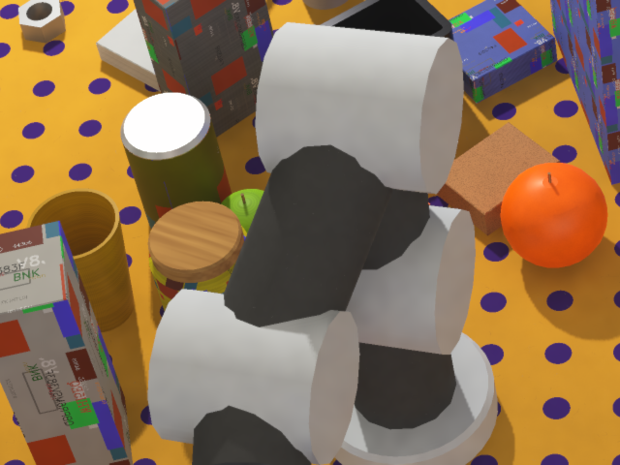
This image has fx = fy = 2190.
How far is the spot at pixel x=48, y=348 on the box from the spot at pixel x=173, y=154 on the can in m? About 0.25 m
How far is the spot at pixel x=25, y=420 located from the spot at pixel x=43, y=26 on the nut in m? About 0.51 m
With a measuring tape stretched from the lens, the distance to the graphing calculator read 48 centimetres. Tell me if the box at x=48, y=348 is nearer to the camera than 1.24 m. No
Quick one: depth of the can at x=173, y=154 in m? About 1.74 m
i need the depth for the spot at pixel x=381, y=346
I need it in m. About 1.54 m
